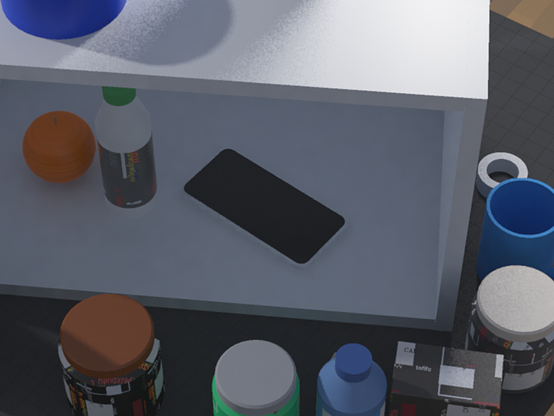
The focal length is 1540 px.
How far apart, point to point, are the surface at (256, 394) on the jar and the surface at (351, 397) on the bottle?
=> 0.08 meters
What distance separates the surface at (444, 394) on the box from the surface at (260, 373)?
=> 0.15 meters
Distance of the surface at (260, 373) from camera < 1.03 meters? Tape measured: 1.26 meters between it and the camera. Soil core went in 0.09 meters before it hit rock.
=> no
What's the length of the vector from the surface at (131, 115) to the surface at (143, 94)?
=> 0.2 meters
